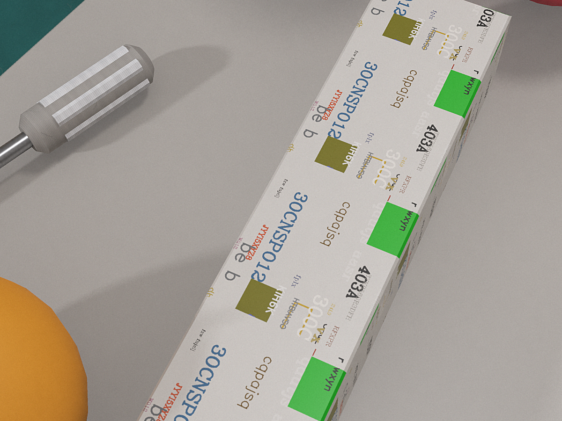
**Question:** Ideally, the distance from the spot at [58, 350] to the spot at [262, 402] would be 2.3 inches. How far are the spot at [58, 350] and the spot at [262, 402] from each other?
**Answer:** Roughly 2.1 inches.

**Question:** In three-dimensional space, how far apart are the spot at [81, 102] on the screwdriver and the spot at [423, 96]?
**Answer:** Roughly 4.5 inches.

